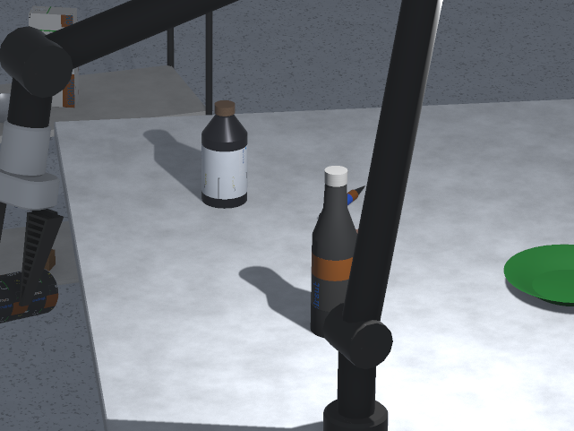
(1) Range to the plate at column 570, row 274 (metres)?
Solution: 3.95 metres
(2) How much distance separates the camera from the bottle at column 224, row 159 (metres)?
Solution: 4.11 metres
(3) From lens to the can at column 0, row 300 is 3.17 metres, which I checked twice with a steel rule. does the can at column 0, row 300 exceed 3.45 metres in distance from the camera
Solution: Nope
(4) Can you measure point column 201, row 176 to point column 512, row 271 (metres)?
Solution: 0.51 metres
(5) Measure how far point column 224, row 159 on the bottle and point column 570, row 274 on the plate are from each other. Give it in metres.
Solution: 0.54 metres
